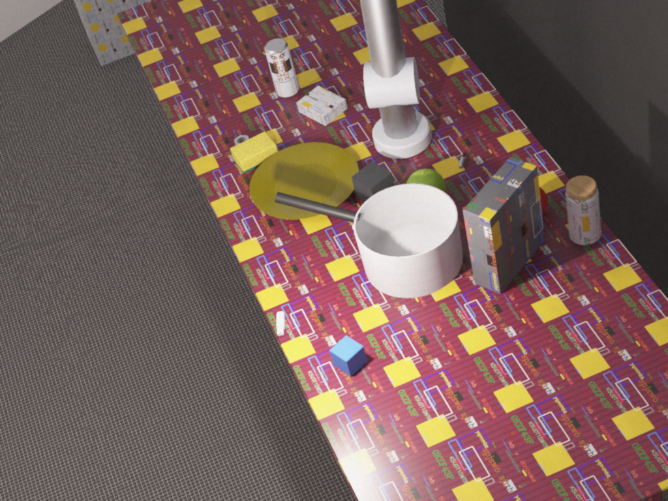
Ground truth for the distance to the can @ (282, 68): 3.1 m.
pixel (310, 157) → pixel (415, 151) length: 0.2 m
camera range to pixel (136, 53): 3.4 m
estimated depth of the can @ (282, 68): 3.1 m
